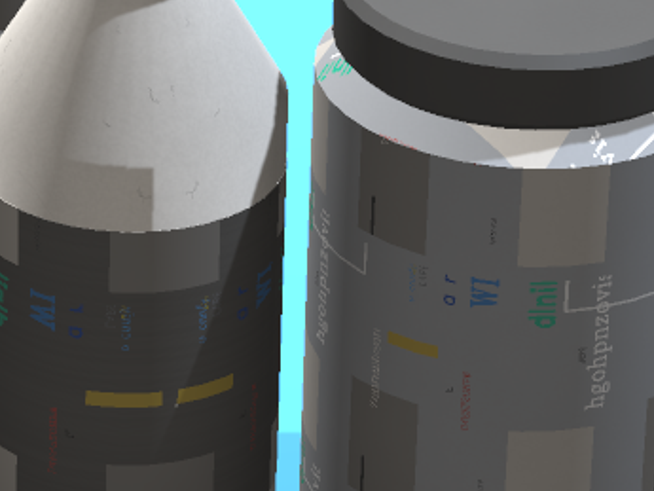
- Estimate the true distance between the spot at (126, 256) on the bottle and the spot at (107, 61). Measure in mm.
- About 36 millimeters.
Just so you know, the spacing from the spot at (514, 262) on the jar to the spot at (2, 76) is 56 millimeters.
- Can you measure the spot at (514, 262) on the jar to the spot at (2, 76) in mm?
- 56 millimeters.
